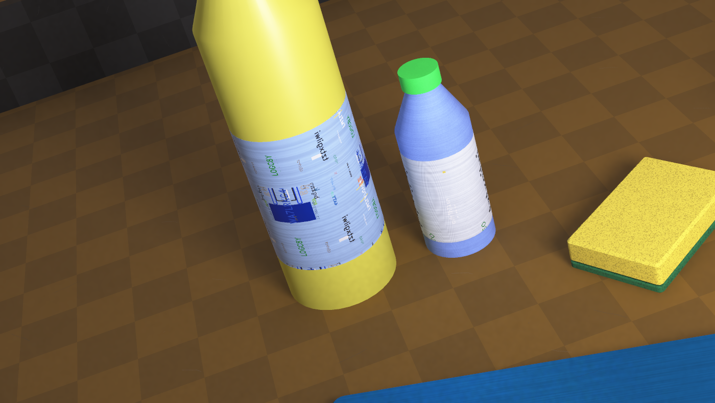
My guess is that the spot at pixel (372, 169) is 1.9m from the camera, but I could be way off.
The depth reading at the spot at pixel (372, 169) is 0.977m.
